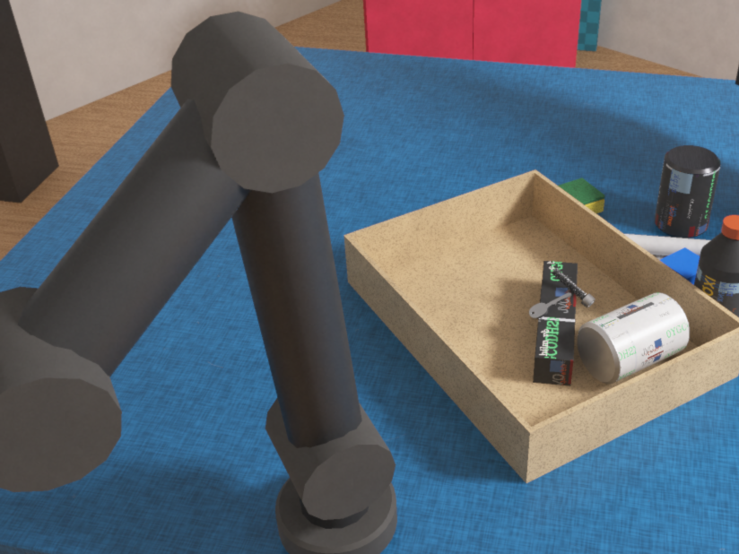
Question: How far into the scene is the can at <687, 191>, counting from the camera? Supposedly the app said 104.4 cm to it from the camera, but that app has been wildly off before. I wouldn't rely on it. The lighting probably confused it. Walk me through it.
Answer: Actual size ~ 12.5 cm
Edge pixels: (679, 237), (695, 145)
Size in pixels = sqrt((695 - 679)**2 + (237 - 145)**2) = 93 px
Focal length ~ 920 px
Distance = focal length * actual size / size in pixels = 920 * 12.5 / 93 = 123.7 cm
